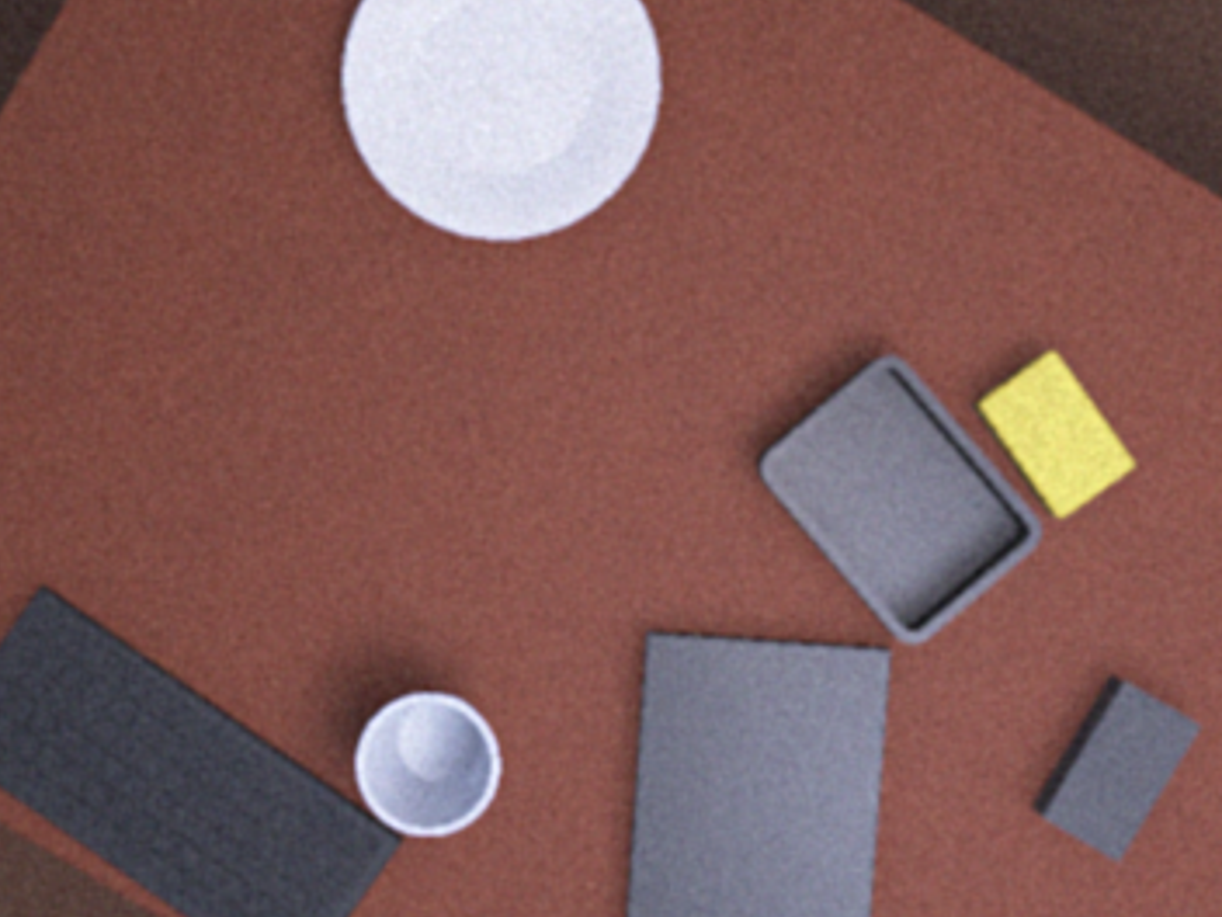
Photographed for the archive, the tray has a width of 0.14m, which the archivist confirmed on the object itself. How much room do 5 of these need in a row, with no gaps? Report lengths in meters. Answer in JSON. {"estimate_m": 0.7}
